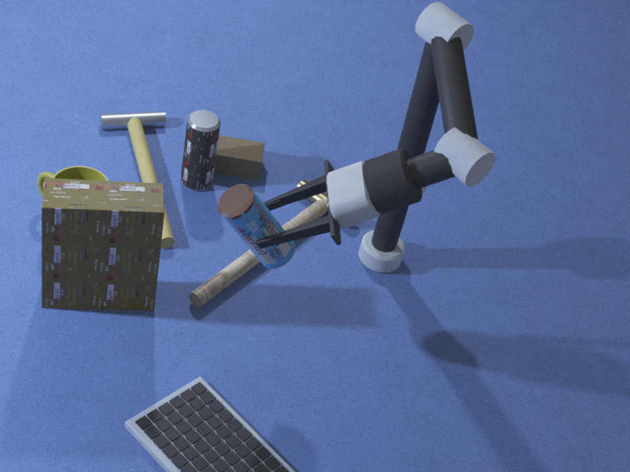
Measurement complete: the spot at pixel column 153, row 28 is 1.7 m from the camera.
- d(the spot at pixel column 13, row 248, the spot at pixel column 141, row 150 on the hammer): 0.2 m
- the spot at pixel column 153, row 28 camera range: 1.7 m
